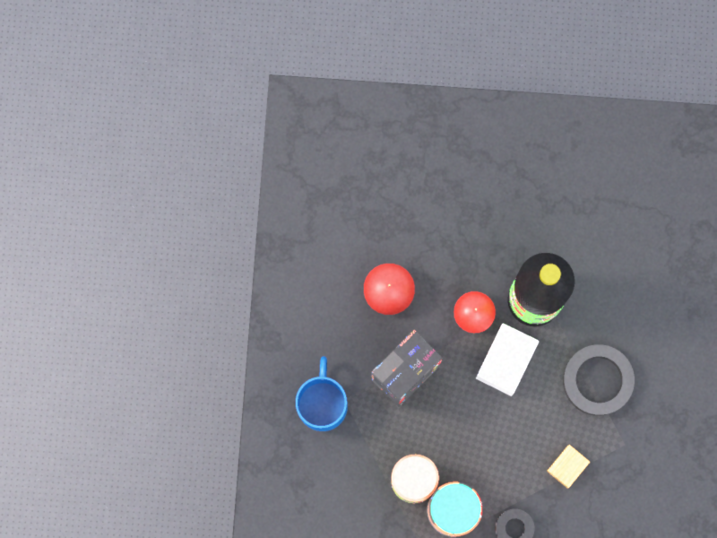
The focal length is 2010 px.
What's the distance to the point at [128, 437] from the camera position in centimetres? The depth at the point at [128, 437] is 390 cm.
390 cm.
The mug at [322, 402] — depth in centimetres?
330 cm.
